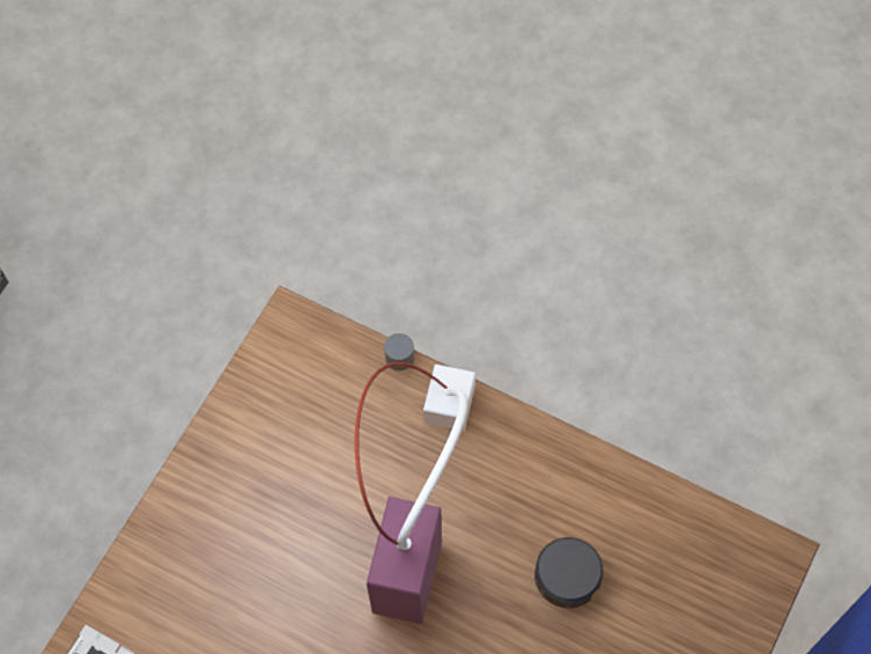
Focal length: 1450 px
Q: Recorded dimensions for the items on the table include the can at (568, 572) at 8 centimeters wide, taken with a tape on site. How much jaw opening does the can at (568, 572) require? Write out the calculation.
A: Physical size ~ 8.0 cm (given)
There's nothing to calculate: the width is 8.0 cm.
